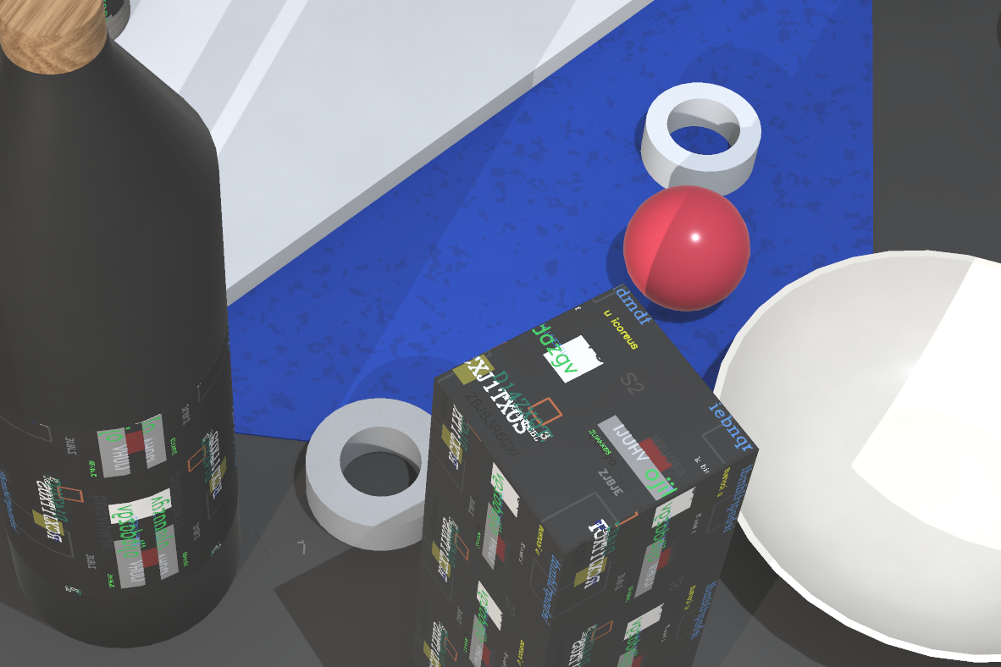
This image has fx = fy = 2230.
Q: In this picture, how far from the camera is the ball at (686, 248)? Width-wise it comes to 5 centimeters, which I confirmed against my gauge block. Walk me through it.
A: Real span ≈ 5.0 cm (given)
Edge pixels: (623, 248), (749, 248)
Apparent span = 749 - 623 = 126 px
Depth = focal length · real span / apparent span = 2230 · 5.0 / 126 = 88.5 cm
